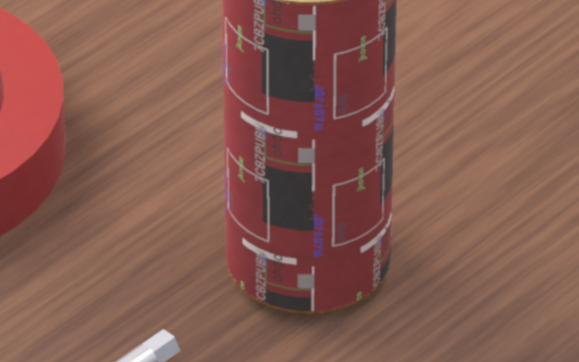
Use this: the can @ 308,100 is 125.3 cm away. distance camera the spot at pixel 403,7 144.9 cm
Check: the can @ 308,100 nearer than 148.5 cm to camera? Yes
